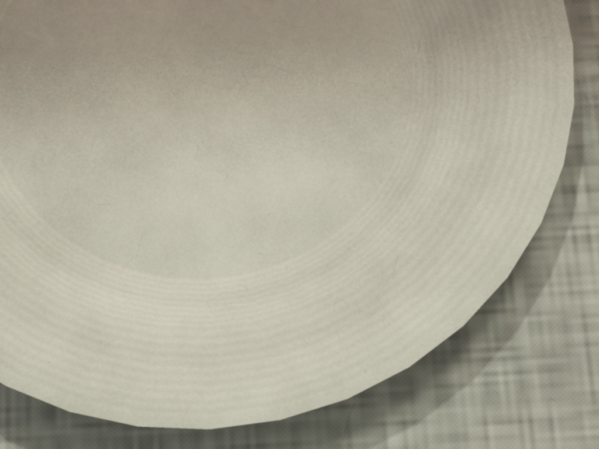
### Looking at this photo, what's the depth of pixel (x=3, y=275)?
Around 48.7 centimeters

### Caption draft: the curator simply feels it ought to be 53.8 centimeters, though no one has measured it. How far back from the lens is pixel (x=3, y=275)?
Around 48.7 centimeters

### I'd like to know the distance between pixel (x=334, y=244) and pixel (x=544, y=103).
Around 7.4 centimeters

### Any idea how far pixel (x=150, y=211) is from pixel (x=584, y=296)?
Around 12.7 centimeters

